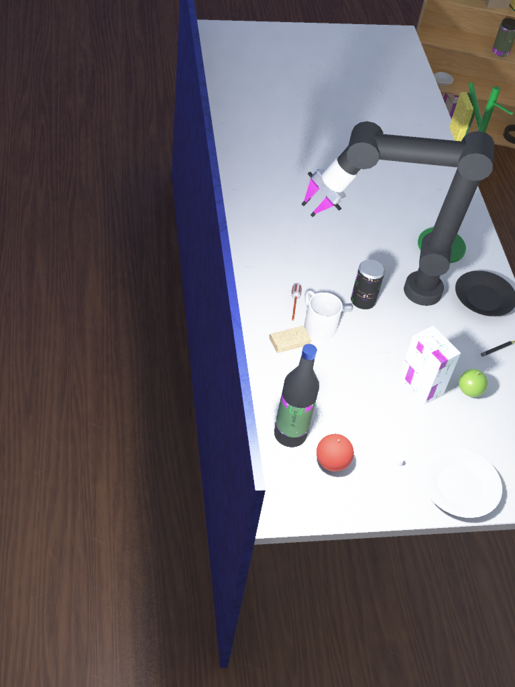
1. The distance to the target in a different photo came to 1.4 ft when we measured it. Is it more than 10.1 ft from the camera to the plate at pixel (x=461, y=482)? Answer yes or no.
No.
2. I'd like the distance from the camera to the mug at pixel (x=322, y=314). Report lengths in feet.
8 ft.
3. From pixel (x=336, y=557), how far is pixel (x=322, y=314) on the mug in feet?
2.5 ft.
